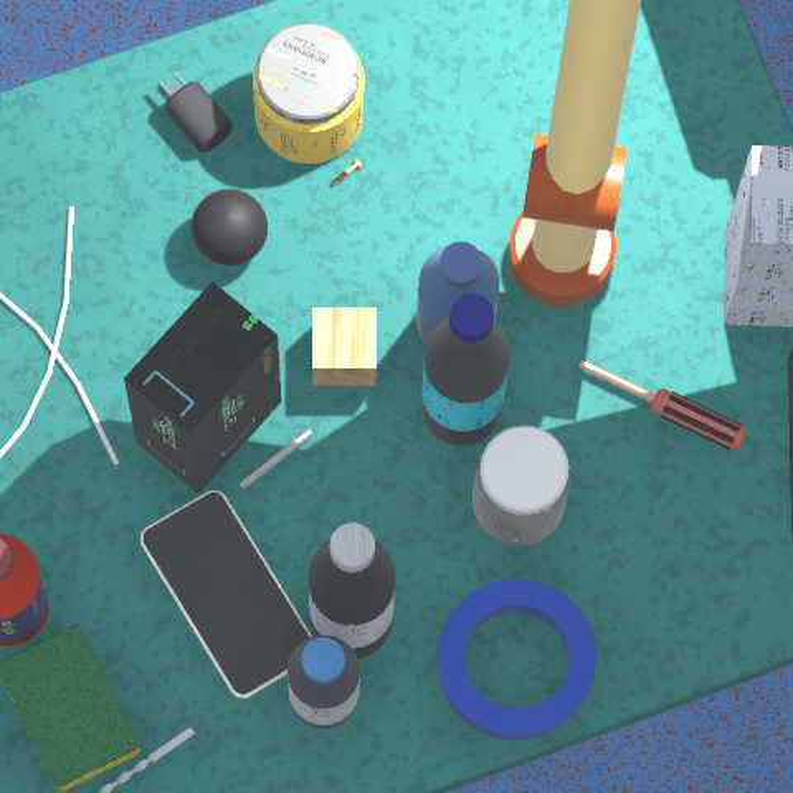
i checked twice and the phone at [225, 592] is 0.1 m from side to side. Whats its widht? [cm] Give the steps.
Actual span = 10.0 cm (from the question)
Answer: 10.0 cm
